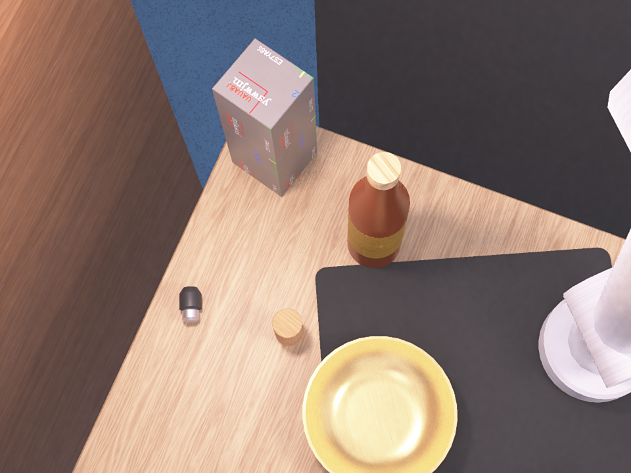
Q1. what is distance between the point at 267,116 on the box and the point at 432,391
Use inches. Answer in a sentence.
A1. A string stretched from the point at 267,116 on the box to the point at 432,391 would measure 13.3 inches.

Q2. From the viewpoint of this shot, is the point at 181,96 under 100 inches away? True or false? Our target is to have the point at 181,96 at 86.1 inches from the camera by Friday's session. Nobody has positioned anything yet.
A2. true

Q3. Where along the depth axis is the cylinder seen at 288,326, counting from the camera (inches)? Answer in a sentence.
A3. Along the camera's viewing axis, the cylinder seen at 288,326 is 39.6 inches out.

